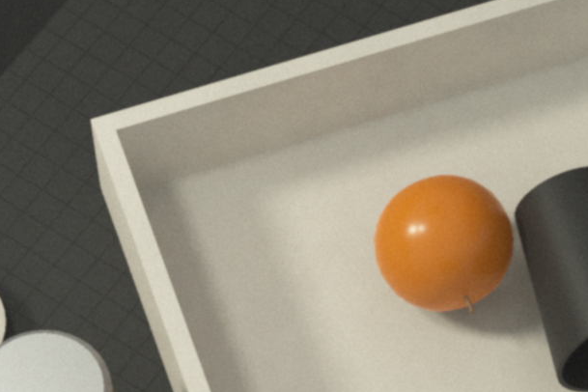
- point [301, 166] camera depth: 1.81 m.
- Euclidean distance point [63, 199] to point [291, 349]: 0.17 m.
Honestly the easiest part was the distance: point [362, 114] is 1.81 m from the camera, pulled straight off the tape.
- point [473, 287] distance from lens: 1.71 m.
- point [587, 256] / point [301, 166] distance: 0.21 m.
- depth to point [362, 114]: 1.81 m.
